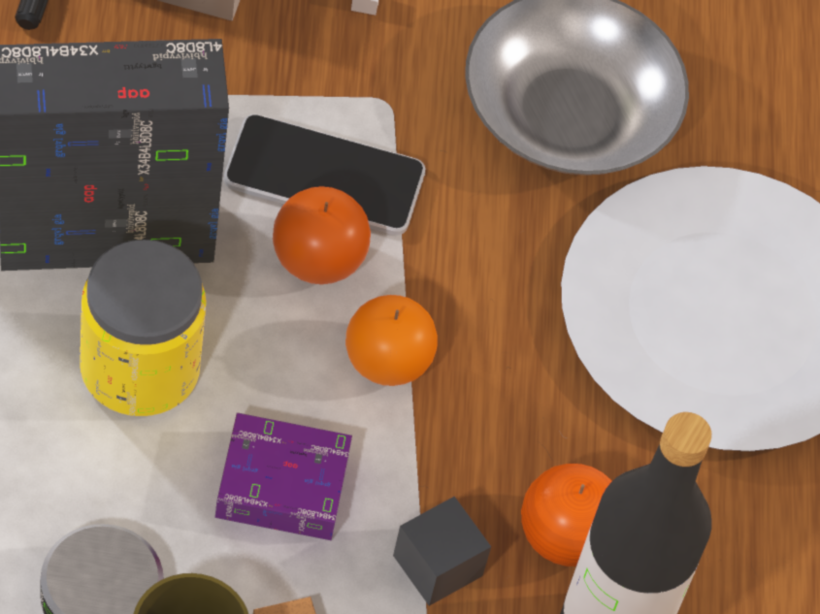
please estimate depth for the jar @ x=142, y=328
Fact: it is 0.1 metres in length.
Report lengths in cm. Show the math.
True size ~ 10.0 cm (as stated)
Endpoints: (139, 415), (146, 240)
Size in the image = sqrt((146 - 139)**2 + (415 - 240)**2) = 175 px
Focal length ~ 2970 px
Distance = focal length * true size / size in the image = 2970 * 10.0 / 175 = 169.7 cm
